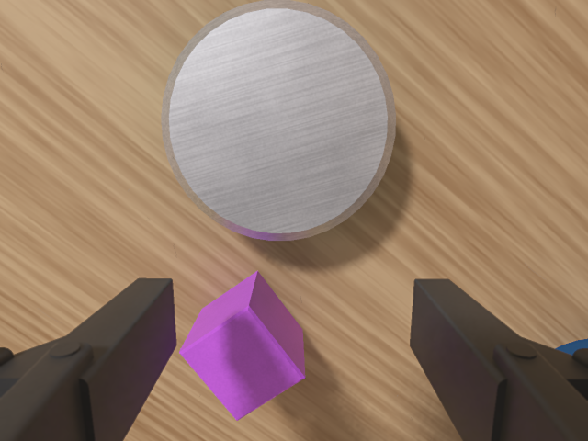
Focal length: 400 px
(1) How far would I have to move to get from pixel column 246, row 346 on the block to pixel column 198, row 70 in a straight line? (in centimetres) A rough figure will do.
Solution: 10 cm
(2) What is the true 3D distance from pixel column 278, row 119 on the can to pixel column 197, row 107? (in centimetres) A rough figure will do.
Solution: 3 cm
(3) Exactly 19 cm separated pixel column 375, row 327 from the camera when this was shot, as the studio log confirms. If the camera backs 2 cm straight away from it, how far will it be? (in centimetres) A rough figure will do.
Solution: 21 cm
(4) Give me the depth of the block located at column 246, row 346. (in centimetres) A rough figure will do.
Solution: 15 cm
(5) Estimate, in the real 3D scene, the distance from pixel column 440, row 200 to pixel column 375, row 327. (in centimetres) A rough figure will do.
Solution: 7 cm
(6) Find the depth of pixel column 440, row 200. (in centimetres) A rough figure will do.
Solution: 18 cm
